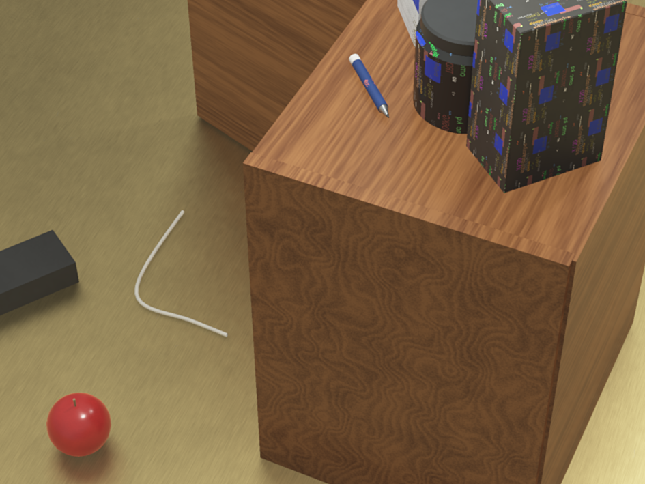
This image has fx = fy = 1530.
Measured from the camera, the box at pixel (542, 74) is 1175 millimetres away.
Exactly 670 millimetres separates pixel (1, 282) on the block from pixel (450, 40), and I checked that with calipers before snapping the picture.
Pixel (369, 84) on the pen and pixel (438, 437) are 325 millimetres apart.
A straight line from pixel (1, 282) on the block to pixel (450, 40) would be 670 millimetres long.
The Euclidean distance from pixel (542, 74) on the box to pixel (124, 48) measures 962 millimetres.
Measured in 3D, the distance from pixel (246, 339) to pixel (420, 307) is 408 millimetres.
